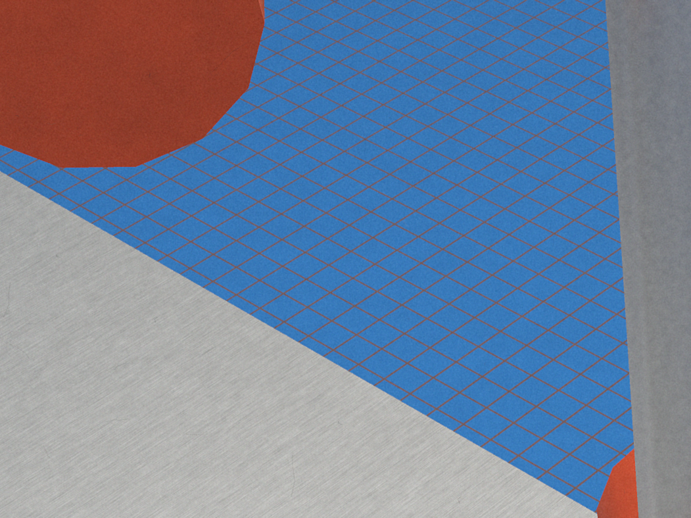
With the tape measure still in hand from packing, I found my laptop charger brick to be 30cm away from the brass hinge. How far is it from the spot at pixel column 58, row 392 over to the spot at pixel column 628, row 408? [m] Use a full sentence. The straight-line distance between the spot at pixel column 58, row 392 and the spot at pixel column 628, row 408 is 1.521 m.
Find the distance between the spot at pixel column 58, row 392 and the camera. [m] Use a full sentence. The camera sees the spot at pixel column 58, row 392 at a depth of 1.283 m.
